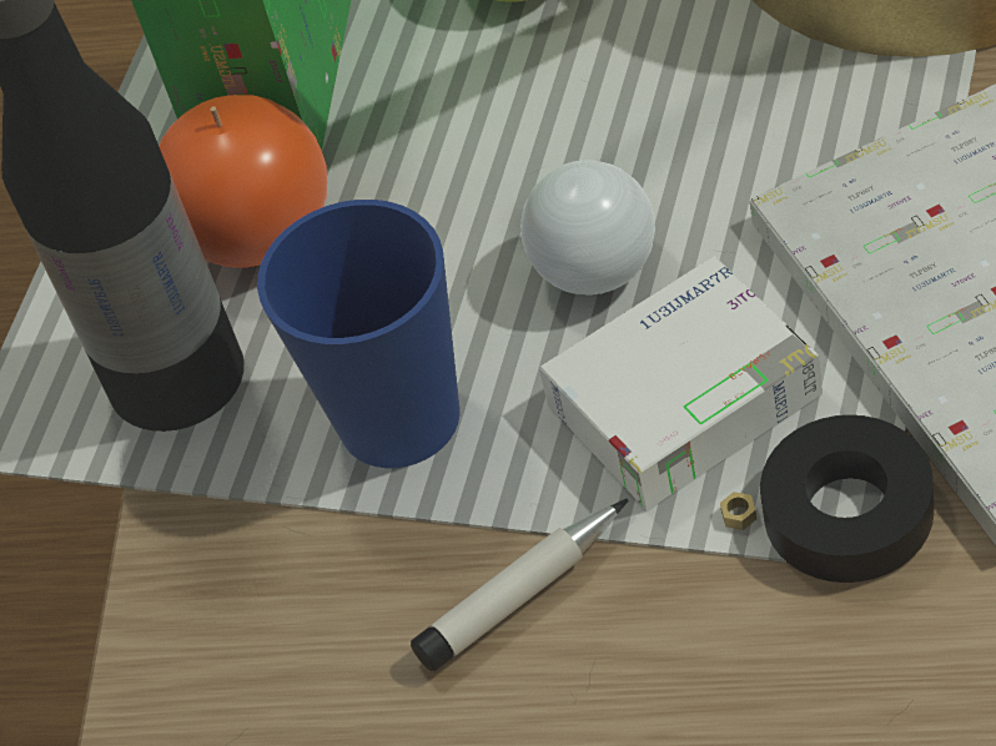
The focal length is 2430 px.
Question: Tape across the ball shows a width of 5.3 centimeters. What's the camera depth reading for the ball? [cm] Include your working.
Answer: True size ≈ 5.3 cm (from the question)
Opposite edges: (521, 227), (654, 227)
Size in the image = 654 - 521 = 133 px
Distance = focal length × true size / size in the image = 2430 × 5.3 / 133 = 96.8 cm
